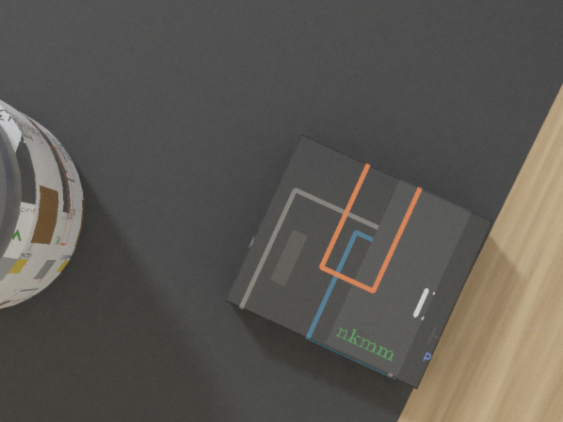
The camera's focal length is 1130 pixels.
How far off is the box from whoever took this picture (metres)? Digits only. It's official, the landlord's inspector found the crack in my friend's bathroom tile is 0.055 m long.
0.462
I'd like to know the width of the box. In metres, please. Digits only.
0.086
